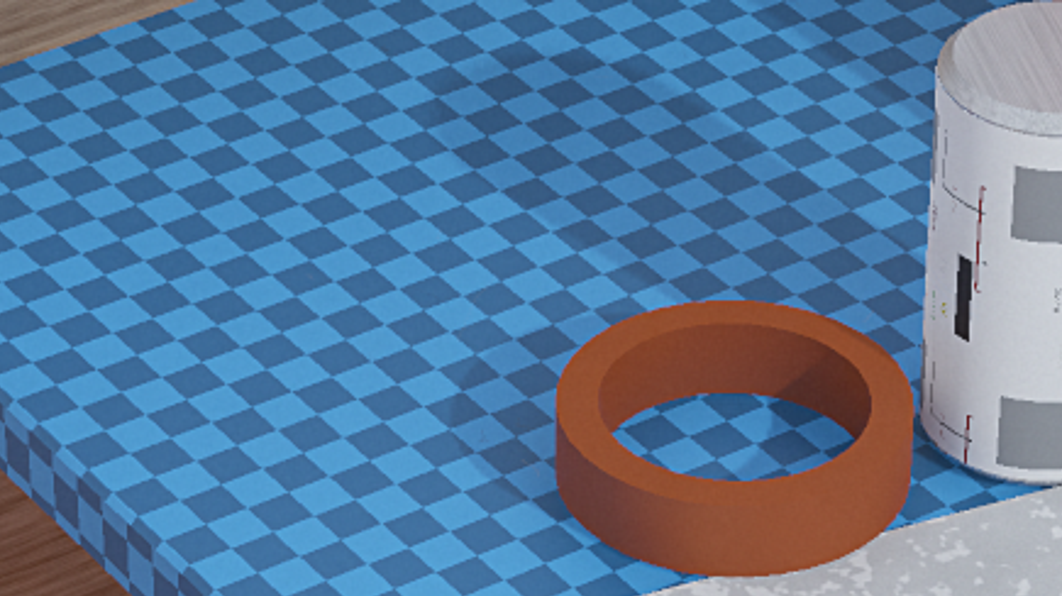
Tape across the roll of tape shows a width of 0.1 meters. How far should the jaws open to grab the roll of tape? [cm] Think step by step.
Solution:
Real span = 10.0 cm (as stated)
There's nothing to calculate: the width is 10.0 cm.
